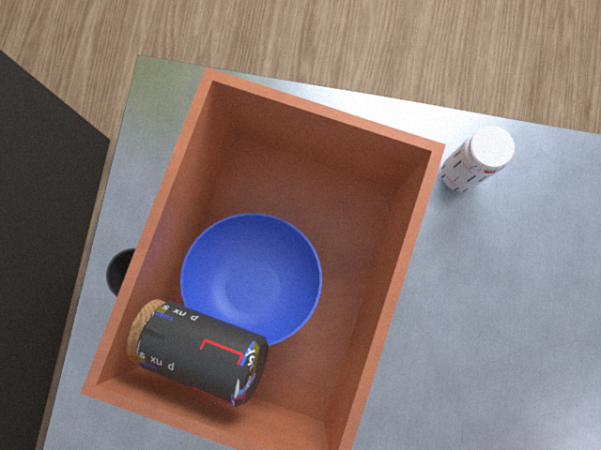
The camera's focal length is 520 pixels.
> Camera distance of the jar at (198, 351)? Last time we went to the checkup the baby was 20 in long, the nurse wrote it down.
Around 22.4 in.
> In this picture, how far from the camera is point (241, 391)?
Around 22.1 in.
